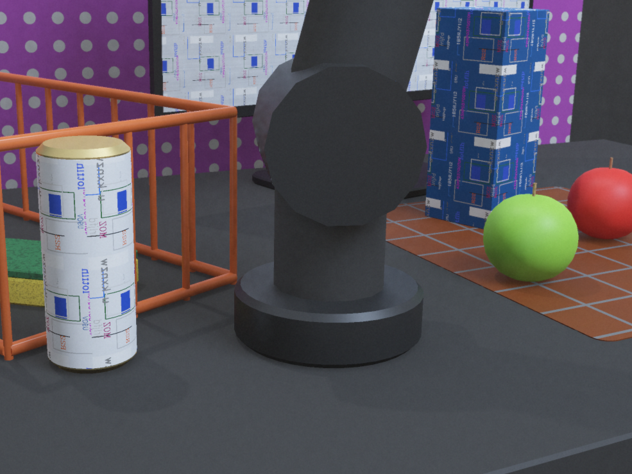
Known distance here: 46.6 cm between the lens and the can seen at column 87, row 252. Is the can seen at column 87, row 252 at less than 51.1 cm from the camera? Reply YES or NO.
YES
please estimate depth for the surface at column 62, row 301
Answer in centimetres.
47.4 cm
